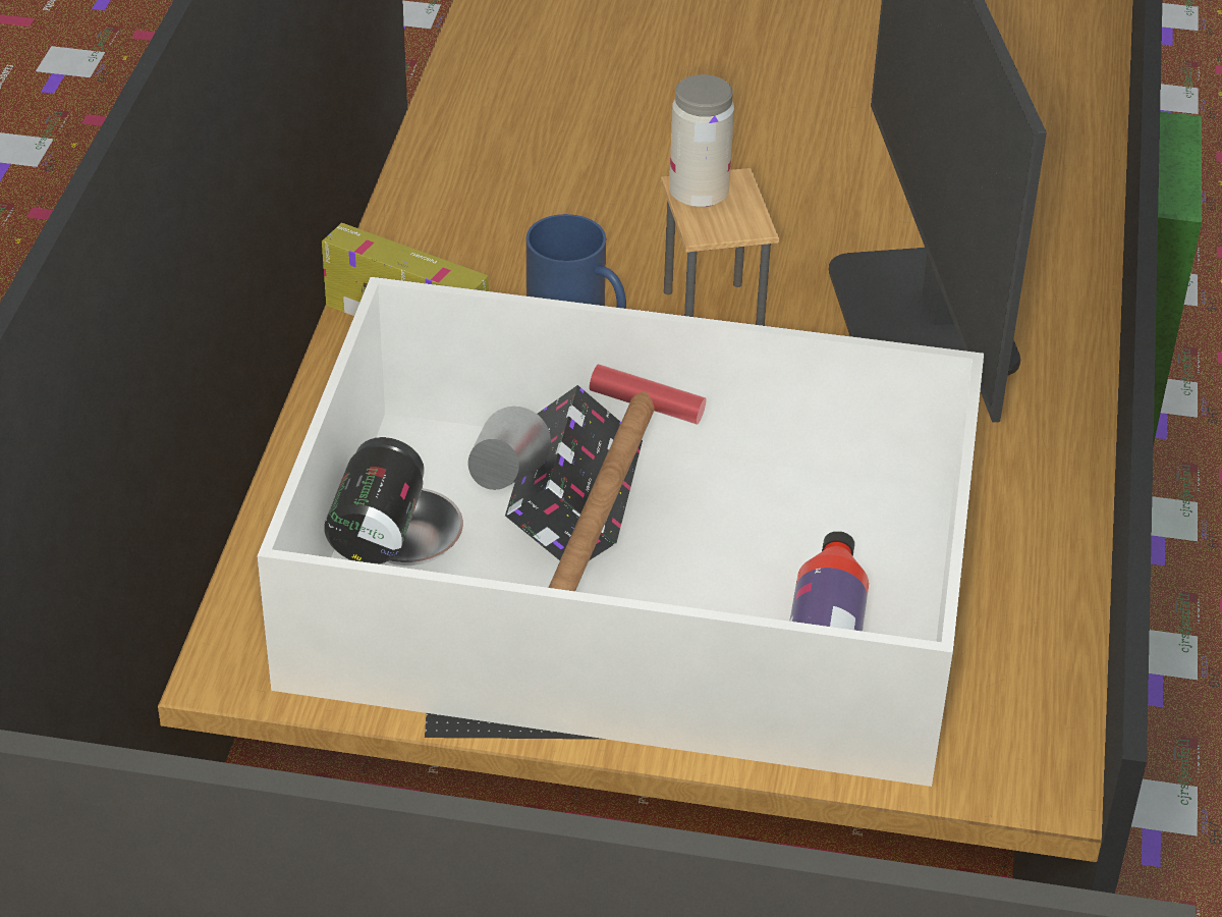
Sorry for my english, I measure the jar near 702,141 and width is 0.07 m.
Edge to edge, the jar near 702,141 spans 0.07 m.
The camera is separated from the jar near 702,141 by 2.92 m.
